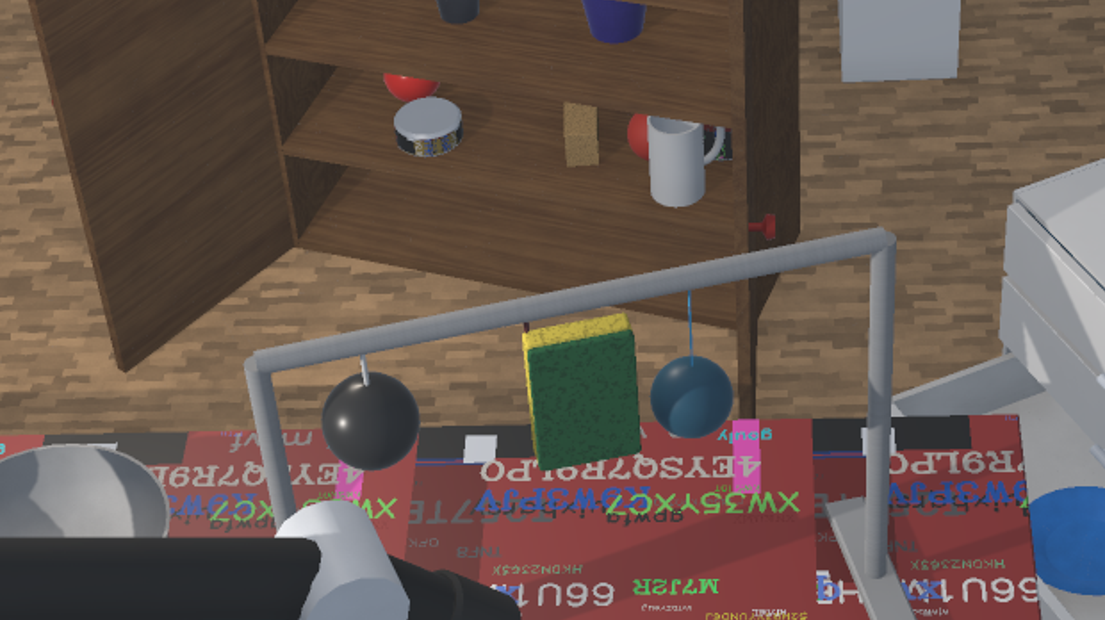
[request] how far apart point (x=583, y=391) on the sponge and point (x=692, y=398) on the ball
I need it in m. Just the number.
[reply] 0.08
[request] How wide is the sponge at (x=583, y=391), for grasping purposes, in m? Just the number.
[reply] 0.07
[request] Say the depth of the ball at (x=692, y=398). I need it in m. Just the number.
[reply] 1.8
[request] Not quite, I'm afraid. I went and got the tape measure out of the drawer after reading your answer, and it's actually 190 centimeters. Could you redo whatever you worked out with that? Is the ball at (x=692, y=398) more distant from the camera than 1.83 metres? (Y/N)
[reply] Y.
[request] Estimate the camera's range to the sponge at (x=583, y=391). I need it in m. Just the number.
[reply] 1.88
